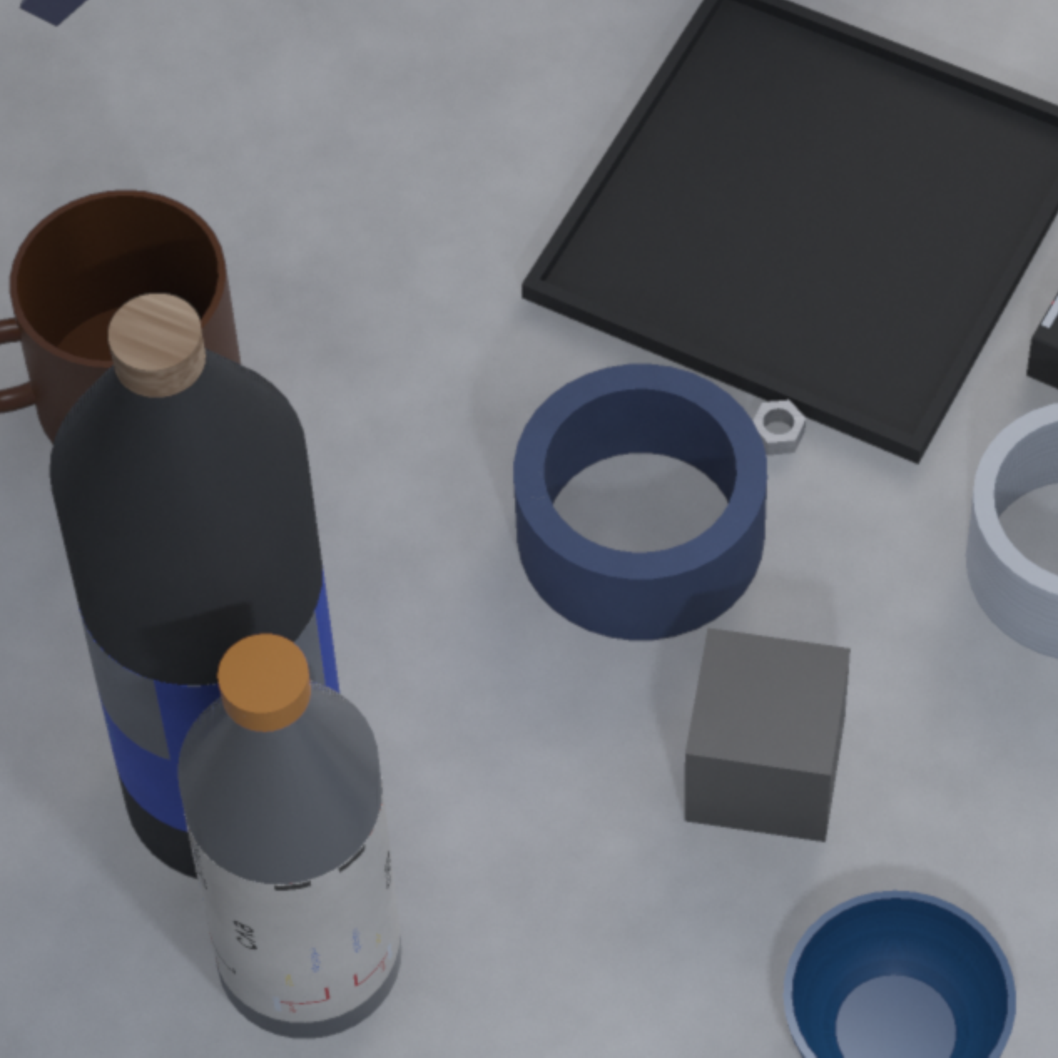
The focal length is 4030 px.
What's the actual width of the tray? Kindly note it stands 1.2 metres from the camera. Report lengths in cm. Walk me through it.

Depth ≈ 120.0 cm, as given
Edge pixels: (621, 130), (1012, 294)
Span in the image = √((1012 - 621)² + (294 - 130)²) = 424 px
Real span = depth × span in the image / focal length = 120.0 × 424 / 4030 = 12.6 cm
